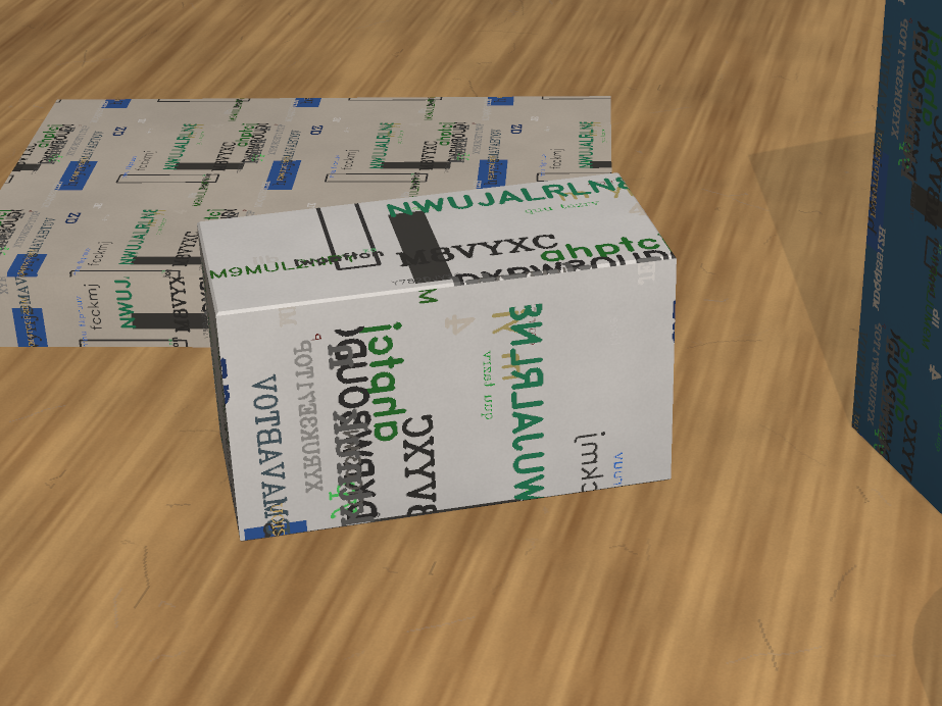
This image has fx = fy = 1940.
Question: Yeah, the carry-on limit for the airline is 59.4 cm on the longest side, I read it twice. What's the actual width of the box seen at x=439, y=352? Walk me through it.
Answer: Depth ≈ 54.8 cm
Edges: (215, 382), (674, 328)
Size in the image = √((674 − 215)² + (382 − 328)²) = 462 px
Actual size = depth × size in the image / focal length = 54.8 × 462 / 1940 = 13.1 cm
